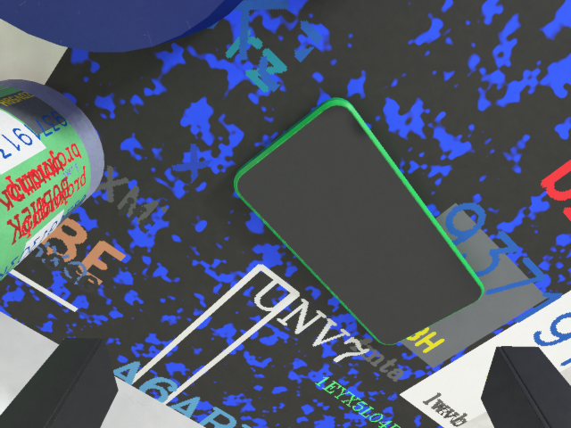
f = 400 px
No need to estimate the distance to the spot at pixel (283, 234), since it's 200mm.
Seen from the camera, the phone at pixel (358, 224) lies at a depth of 196mm.
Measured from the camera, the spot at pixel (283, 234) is 200mm away.
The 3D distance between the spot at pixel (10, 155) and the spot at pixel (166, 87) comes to 68mm.
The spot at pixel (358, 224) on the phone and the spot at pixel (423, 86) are 69mm apart.
